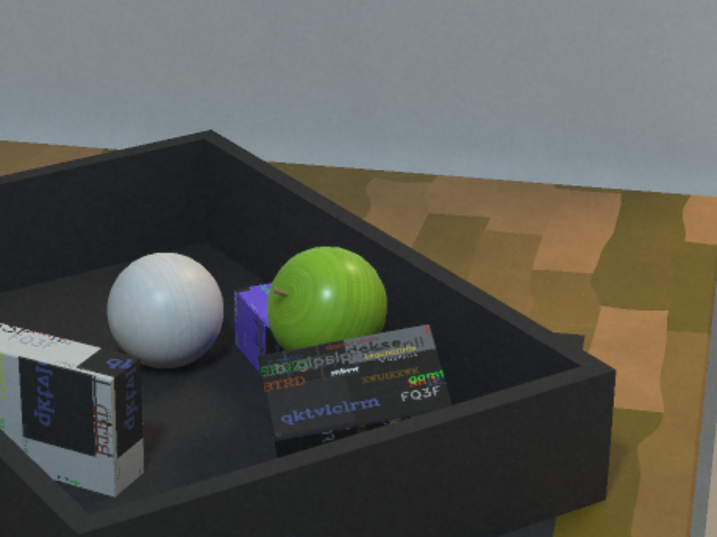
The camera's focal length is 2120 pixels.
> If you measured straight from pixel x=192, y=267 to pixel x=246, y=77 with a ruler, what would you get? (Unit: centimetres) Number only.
39.1
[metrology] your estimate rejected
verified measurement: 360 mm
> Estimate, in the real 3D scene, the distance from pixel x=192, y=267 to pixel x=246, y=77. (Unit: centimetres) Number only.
36
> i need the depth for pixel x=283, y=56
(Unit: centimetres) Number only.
142.8
